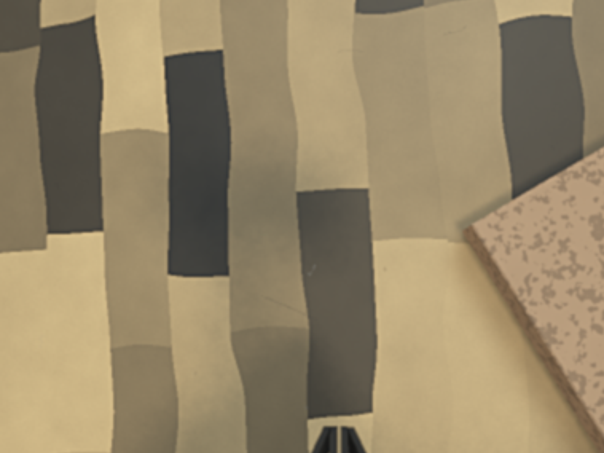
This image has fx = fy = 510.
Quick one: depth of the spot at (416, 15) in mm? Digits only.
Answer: 251
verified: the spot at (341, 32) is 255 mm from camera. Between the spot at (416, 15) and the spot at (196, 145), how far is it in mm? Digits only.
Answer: 121
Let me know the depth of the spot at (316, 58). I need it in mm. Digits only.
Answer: 255
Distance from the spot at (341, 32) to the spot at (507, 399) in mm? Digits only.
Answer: 186
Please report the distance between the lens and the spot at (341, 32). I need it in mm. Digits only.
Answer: 255
